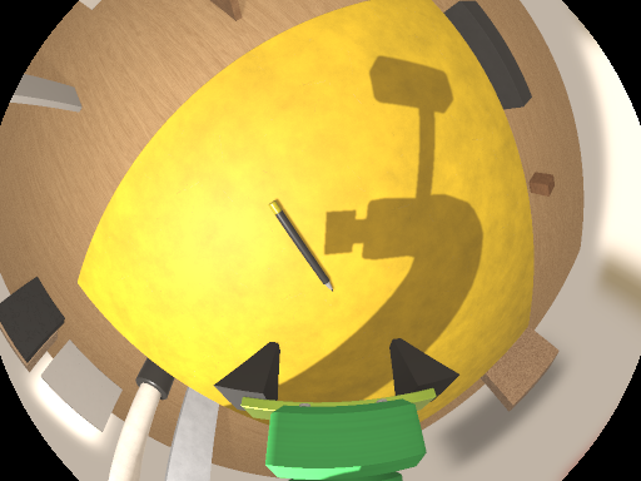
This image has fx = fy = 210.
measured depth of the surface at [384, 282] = 31.2 centimetres
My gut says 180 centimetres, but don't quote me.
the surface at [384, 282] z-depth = 31.2 centimetres
